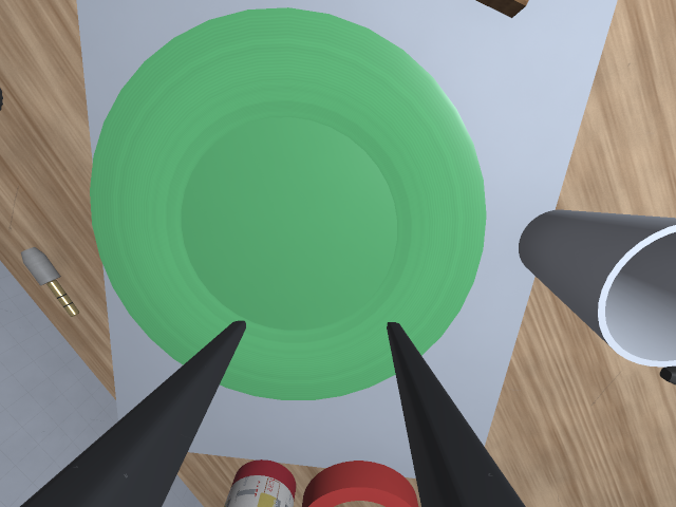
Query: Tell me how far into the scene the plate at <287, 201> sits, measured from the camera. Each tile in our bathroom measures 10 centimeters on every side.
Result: 22.2 centimeters
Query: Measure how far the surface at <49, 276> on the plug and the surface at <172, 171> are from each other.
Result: 12.4 centimeters
